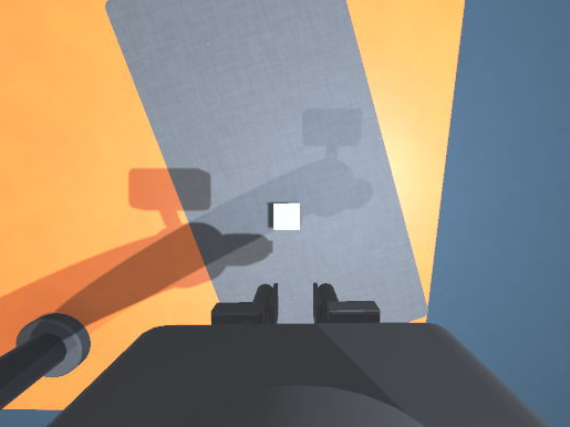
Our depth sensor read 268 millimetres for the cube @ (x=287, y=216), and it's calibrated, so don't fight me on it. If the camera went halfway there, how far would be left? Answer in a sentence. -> It works out to 134 millimetres.
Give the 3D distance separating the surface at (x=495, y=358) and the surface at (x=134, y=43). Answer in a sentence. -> From the surface at (x=495, y=358) to the surface at (x=134, y=43) it is 1249 millimetres.
